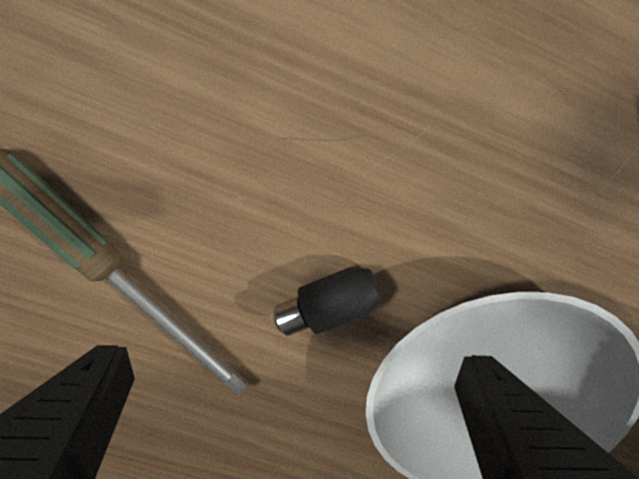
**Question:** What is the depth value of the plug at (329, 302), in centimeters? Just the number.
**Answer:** 17

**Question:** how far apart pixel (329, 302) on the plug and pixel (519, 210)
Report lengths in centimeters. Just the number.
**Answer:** 8

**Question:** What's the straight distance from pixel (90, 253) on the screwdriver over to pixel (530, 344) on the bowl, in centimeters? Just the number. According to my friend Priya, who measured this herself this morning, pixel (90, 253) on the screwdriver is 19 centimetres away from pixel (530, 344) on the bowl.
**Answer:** 19

